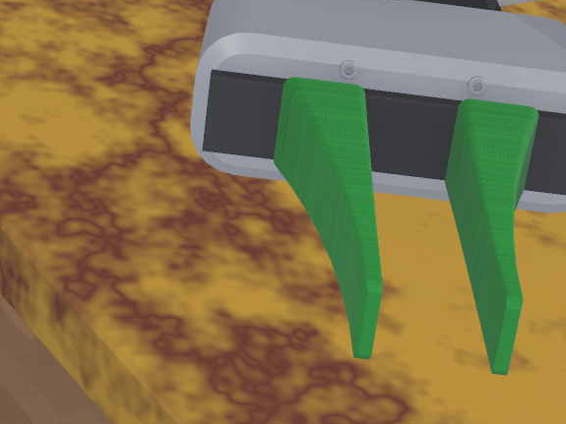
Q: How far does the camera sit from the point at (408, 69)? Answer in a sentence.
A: In camera coordinates, the point at (408, 69) has a depth of 0.39 m.
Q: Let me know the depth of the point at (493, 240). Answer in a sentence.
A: Measured from the camera, the point at (493, 240) is 0.313 m away.
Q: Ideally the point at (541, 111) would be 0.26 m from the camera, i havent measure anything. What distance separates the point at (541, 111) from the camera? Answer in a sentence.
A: The depth of the point at (541, 111) is 0.392 m.
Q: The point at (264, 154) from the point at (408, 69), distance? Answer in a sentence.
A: The straight-line distance between the point at (264, 154) and the point at (408, 69) is 0.044 m.
